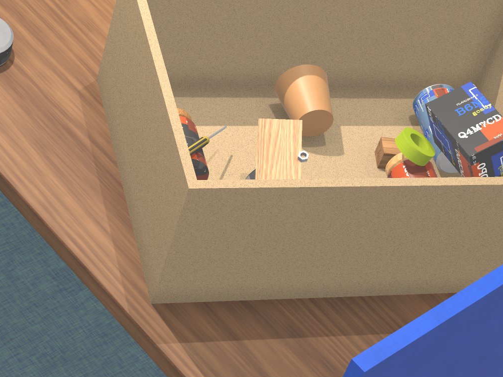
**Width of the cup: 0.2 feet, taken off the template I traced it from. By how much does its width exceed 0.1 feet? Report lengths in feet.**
0.1 feet.

